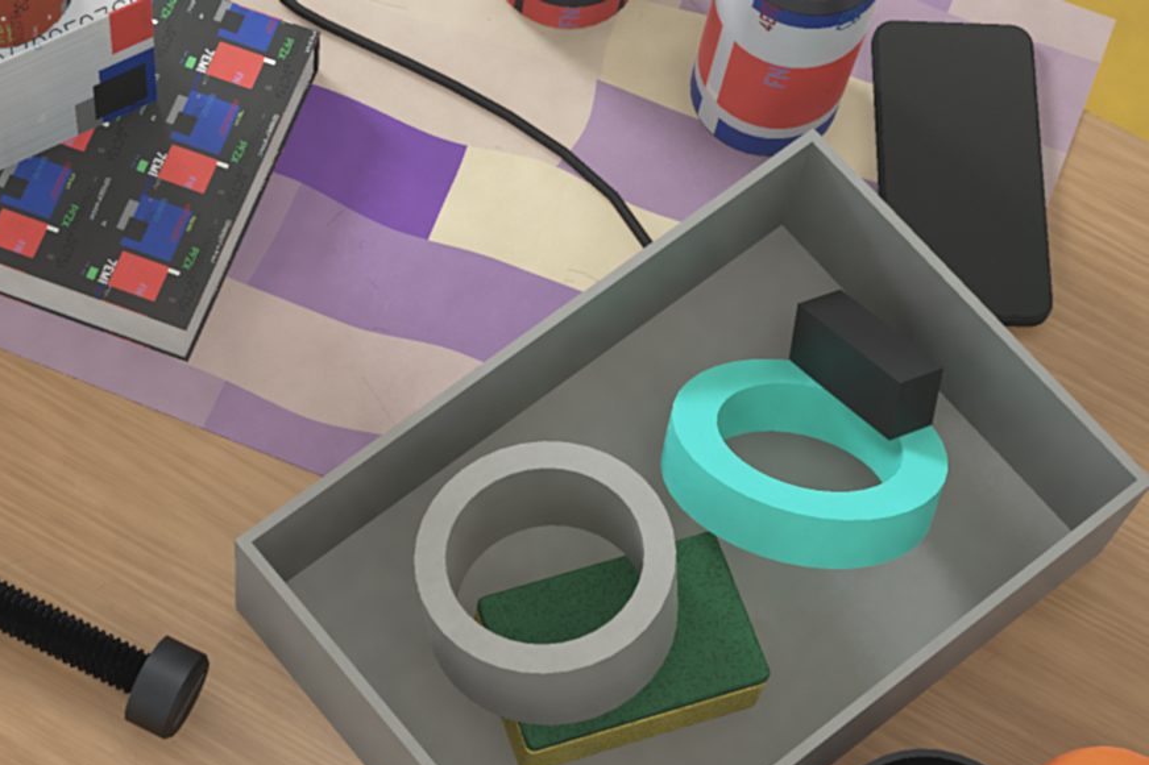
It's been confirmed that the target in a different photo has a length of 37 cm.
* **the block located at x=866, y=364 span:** 7 cm
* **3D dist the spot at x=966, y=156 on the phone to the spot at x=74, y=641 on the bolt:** 45 cm
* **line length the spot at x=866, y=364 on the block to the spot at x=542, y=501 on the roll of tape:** 14 cm
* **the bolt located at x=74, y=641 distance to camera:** 113 cm
